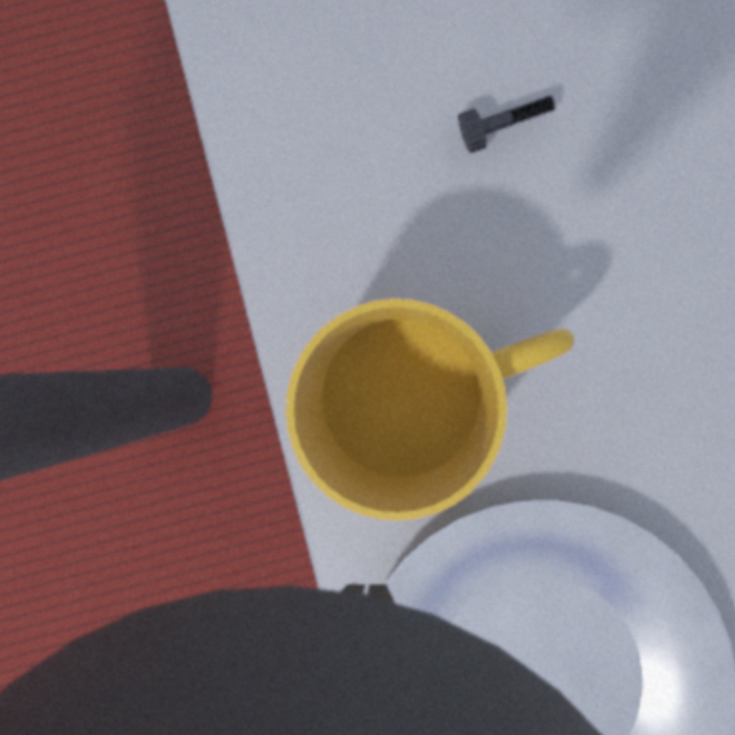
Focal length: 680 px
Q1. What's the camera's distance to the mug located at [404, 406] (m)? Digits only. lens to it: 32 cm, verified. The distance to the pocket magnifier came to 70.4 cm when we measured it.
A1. 0.32

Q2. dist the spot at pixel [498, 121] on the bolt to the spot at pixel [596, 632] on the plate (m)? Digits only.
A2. 0.243

